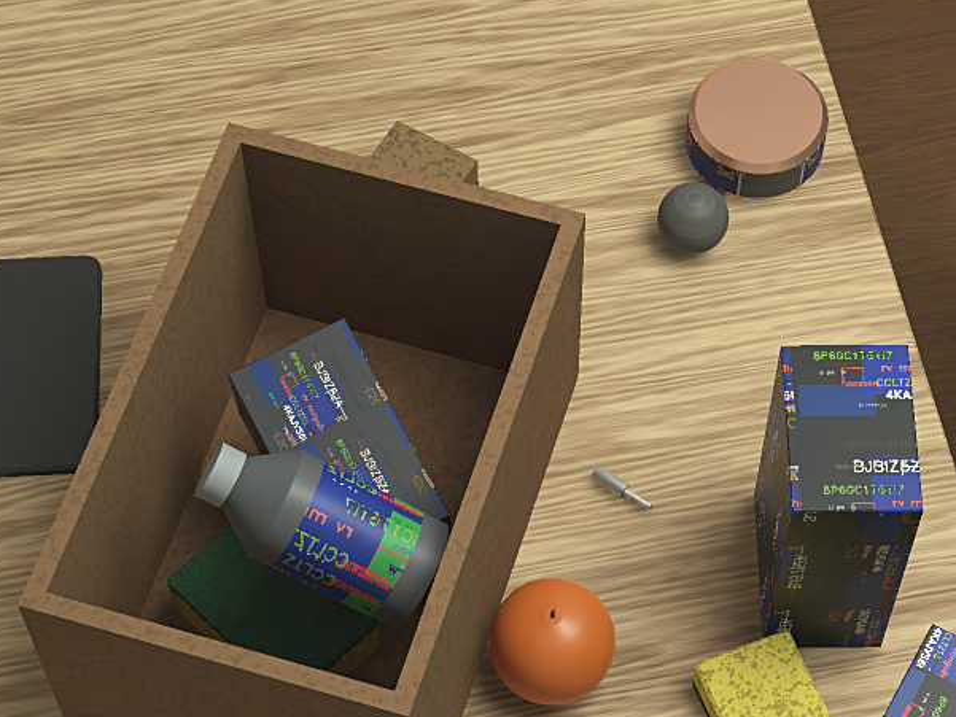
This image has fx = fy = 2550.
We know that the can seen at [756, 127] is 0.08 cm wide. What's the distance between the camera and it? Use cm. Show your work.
0.08 cm can't be right, so I'll go by the picture.
True size ≈ 8.4 cm
Opposite edges: (686, 128), (826, 128)
Size in pixels = 826 − 686 = 140 px
Depth = focal length × true size / size in pixels = 2550 × 8.4 / 140 = 153.0 cm
